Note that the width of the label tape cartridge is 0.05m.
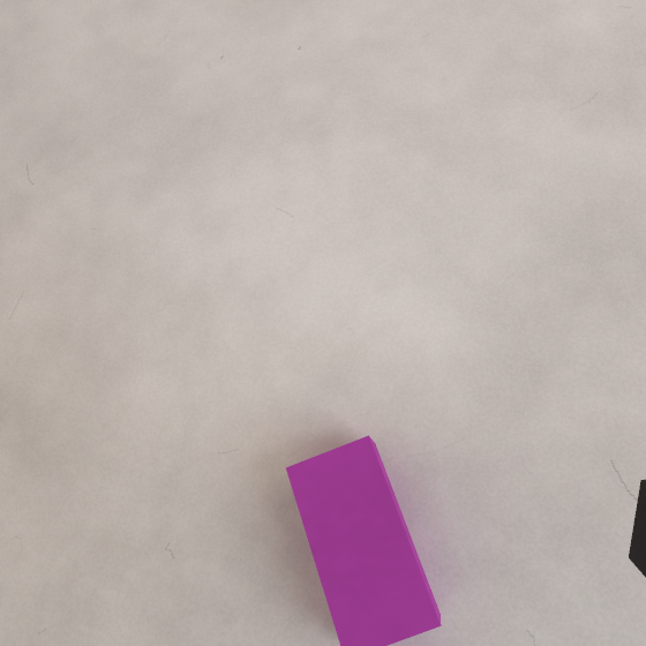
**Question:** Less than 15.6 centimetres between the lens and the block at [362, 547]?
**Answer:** yep

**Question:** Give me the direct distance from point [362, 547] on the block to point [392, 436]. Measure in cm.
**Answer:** 3.2 centimetres

